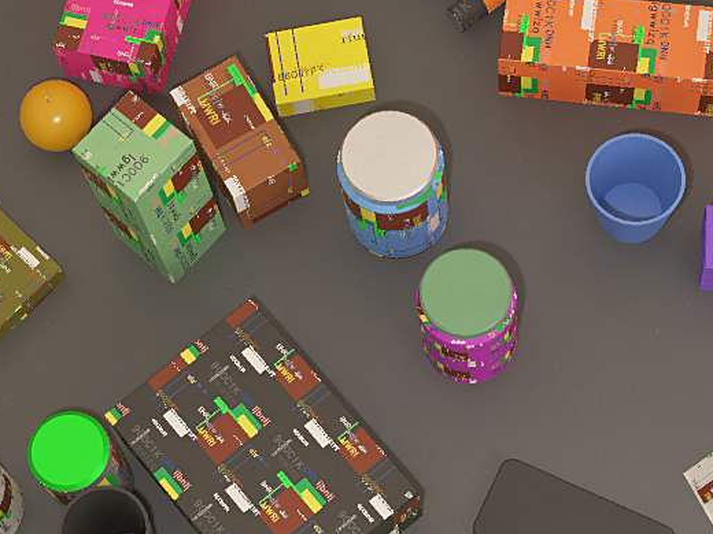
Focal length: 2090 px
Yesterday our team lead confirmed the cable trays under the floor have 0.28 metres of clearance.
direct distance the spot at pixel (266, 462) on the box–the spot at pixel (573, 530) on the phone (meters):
0.26
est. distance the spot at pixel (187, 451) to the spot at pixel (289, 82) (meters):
0.36
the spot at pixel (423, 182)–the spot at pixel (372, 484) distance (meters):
0.25
